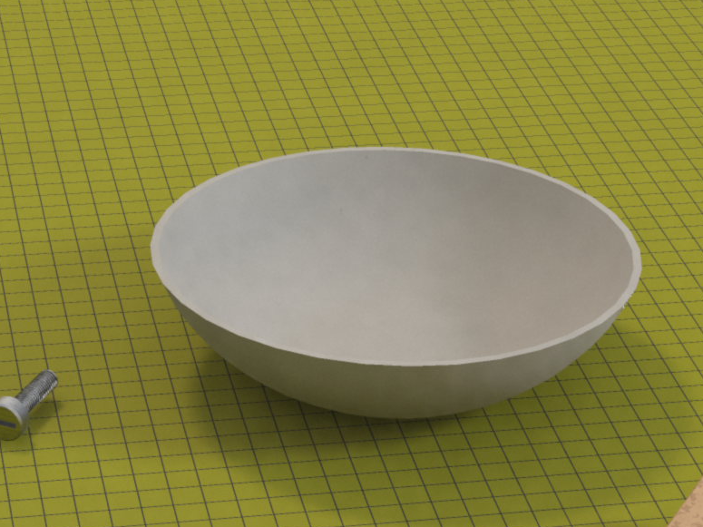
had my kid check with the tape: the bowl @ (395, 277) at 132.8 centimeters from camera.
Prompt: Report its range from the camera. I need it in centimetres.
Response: The bowl @ (395, 277) is at a depth of 132.8 centimeters.

